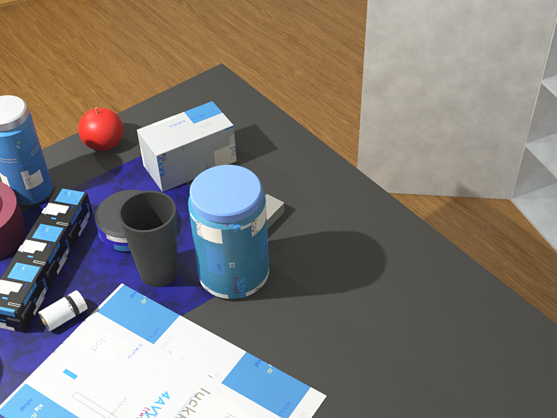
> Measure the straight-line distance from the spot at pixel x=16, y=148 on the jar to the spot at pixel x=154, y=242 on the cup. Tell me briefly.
Roughly 23.8 centimeters.
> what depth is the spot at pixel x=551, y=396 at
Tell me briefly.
Roughly 92.5 centimeters from the viewpoint.
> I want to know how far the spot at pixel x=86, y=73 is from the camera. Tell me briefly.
259.8 centimeters or so.
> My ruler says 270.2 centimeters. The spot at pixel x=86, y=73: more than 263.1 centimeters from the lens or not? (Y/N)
Y.
